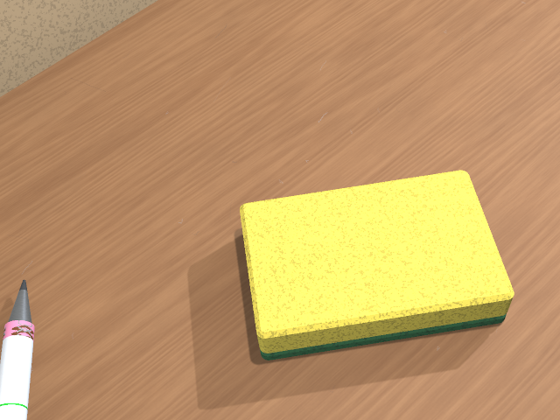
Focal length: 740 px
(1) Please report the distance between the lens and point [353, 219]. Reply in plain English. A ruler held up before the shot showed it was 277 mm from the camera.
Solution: The depth is 277 mm.
